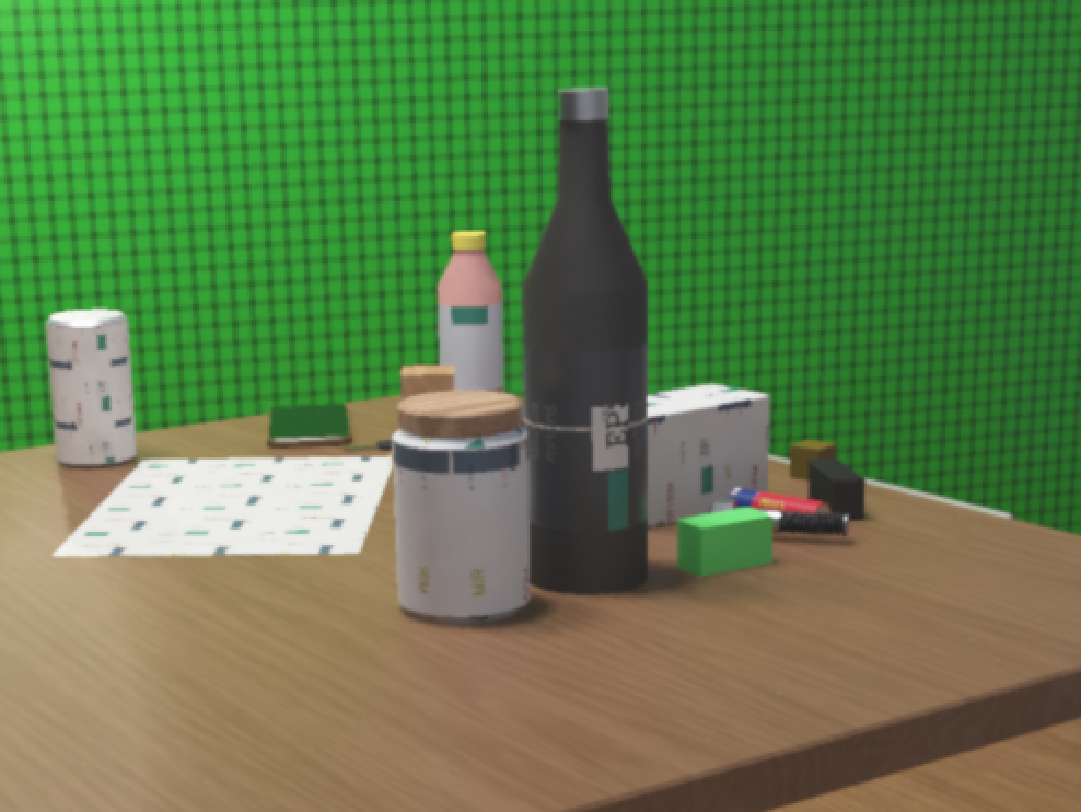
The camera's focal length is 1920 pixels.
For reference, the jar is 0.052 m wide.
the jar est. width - 0.052 m
